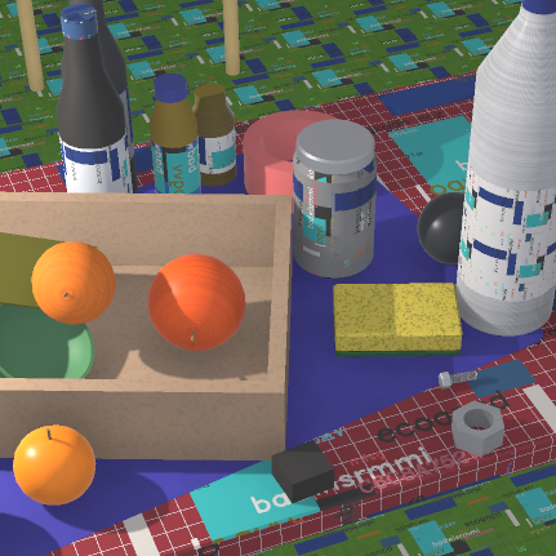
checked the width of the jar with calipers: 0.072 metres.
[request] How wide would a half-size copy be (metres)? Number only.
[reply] 0.036
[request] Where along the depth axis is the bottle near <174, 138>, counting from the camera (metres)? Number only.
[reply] 1.292
